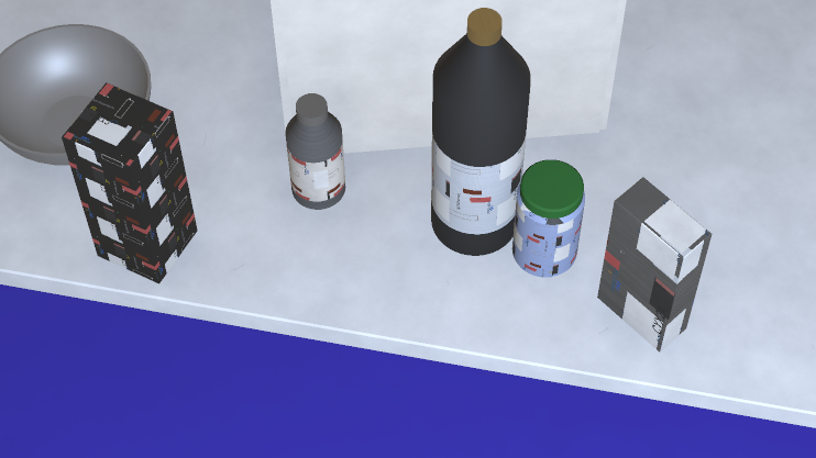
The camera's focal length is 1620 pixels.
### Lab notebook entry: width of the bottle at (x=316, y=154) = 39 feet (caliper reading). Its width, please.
About 0.2 feet, going by the photo. Is 39 feet a typo?

